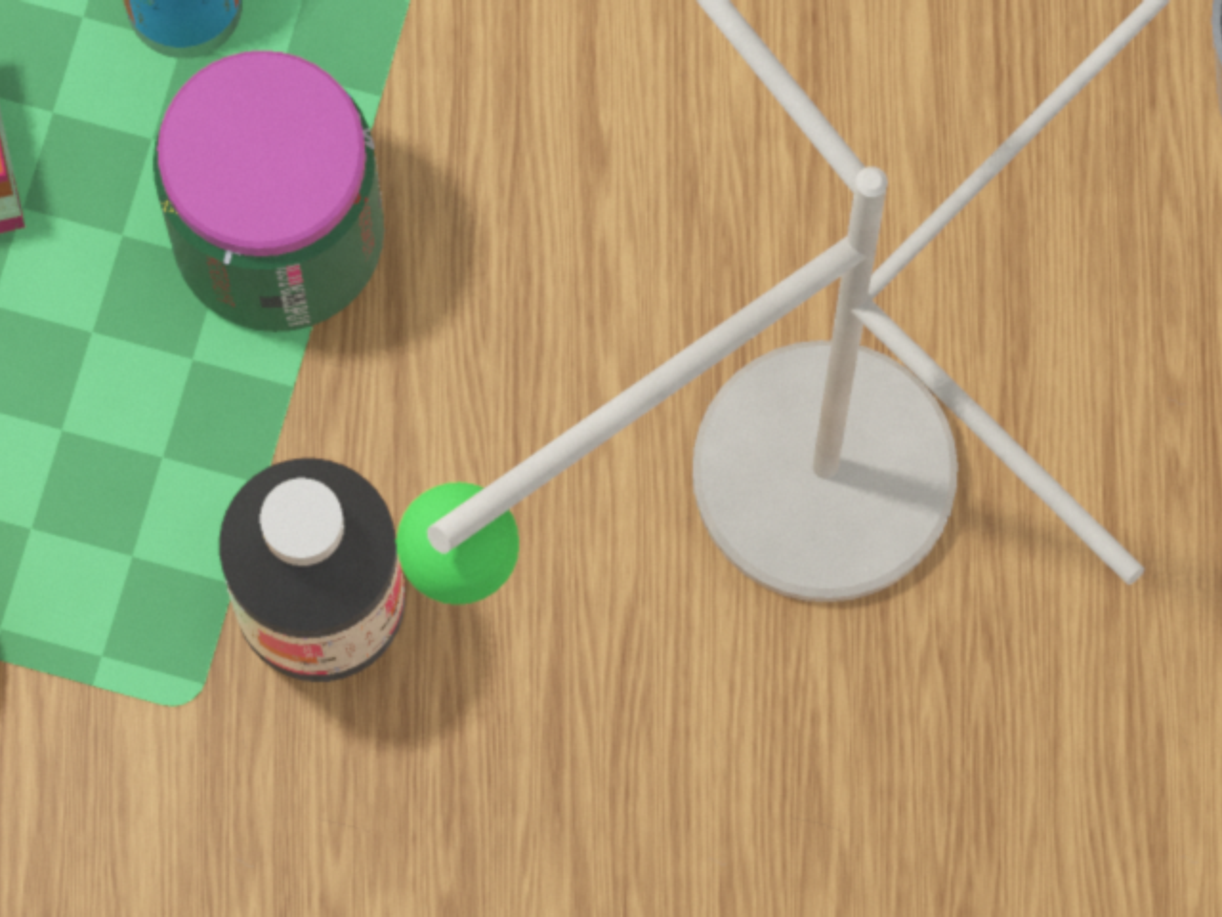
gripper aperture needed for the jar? Around 8 centimetres
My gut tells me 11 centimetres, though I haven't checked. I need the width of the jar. Around 8 centimetres
